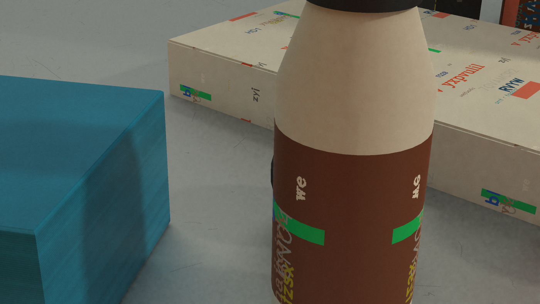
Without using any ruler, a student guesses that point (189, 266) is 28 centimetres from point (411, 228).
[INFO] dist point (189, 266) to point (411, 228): 8.9 centimetres
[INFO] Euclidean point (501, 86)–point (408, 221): 15.7 centimetres
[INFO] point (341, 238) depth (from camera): 19.7 centimetres
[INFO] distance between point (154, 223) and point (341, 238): 9.3 centimetres
